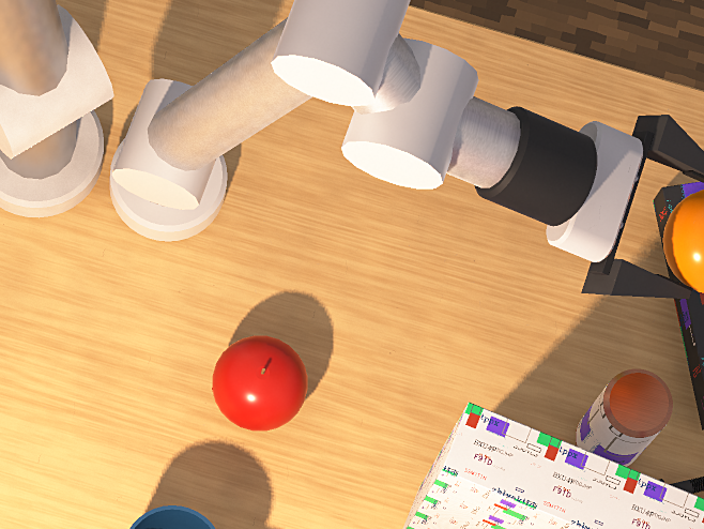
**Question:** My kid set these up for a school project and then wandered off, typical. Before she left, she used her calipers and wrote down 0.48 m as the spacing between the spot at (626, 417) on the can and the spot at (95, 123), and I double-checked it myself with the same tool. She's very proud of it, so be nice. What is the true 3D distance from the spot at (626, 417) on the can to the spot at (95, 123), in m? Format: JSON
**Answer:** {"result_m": 0.48}

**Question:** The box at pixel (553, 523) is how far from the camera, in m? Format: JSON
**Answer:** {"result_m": 2.02}

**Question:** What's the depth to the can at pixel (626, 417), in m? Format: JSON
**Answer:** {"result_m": 2.19}

